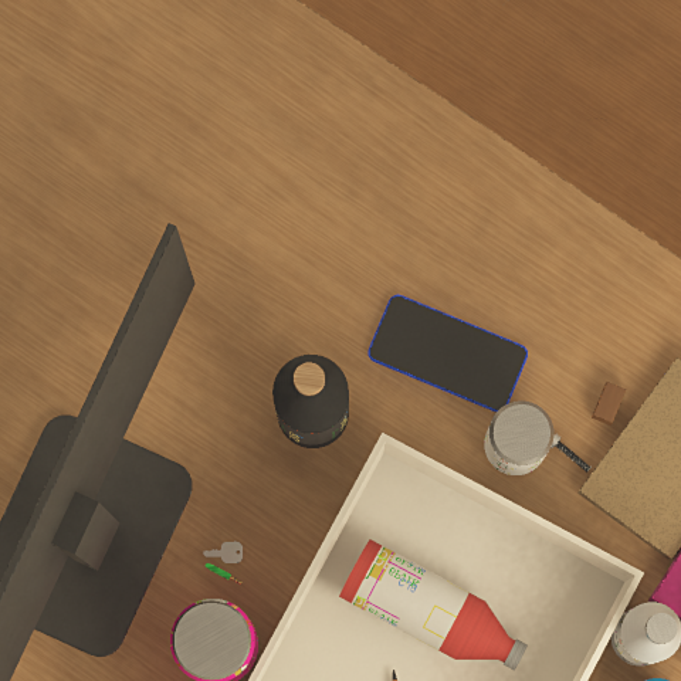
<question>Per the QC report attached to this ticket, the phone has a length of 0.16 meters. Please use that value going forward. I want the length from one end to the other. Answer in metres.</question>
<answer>0.16 meters.</answer>
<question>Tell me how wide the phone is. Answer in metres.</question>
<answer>~0.08 meters.</answer>
